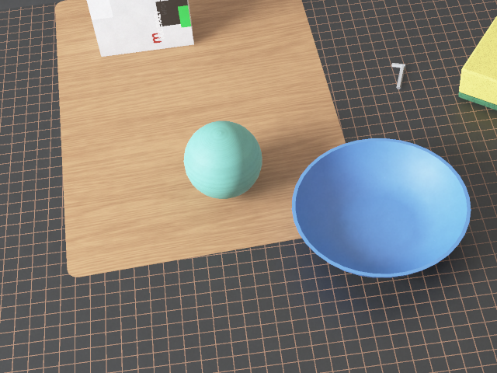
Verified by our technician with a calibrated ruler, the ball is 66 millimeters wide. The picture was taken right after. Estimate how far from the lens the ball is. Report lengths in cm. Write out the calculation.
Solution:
True size = 6.6 cm (given)
Edges: (184, 159), (261, 159)
Size in the image = 261 - 184 = 77 px
Focal length ~ 970 px
Distance = focal length * true size / size in the image = 970 * 6.6 / 77 = 83.1 cm
